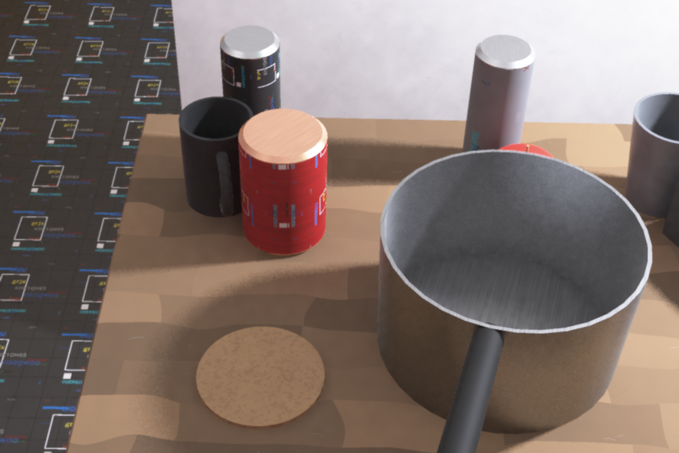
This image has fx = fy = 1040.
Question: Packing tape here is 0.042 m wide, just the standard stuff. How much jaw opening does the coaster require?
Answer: approximately 0.099 m

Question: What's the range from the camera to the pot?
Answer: approximately 0.899 m

